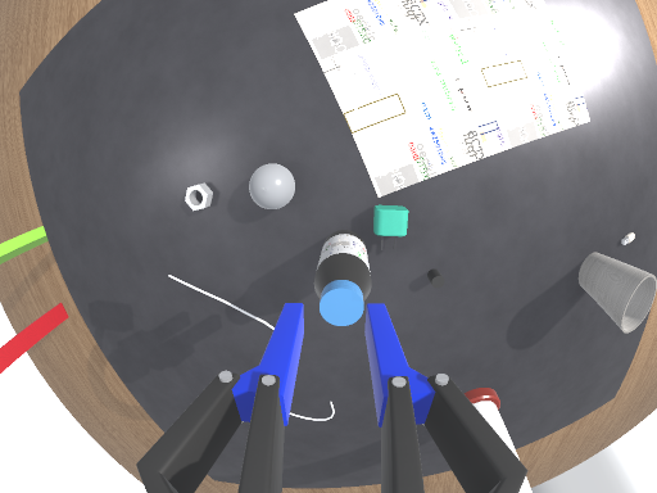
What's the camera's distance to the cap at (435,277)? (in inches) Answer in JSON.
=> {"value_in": 10.8}
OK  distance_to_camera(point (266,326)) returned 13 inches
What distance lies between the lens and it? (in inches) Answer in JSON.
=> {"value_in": 13}
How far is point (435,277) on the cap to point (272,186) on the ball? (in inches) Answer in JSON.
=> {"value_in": 7.2}
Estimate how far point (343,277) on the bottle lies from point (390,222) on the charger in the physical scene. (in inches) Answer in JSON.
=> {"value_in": 3.4}
